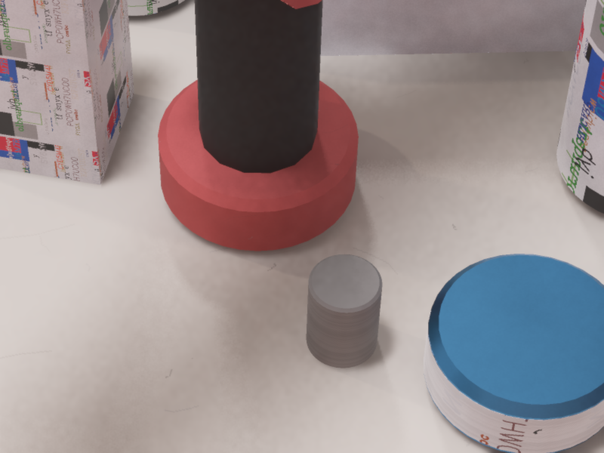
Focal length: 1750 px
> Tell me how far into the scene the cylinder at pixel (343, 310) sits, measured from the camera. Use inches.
28.3 inches.
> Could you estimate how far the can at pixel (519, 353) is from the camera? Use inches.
28.2 inches.
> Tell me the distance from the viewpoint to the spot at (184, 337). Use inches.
29.9 inches.
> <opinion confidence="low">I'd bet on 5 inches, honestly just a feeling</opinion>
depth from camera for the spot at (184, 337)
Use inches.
29.9 inches.
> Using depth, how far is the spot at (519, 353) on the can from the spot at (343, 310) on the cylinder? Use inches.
2.9 inches.
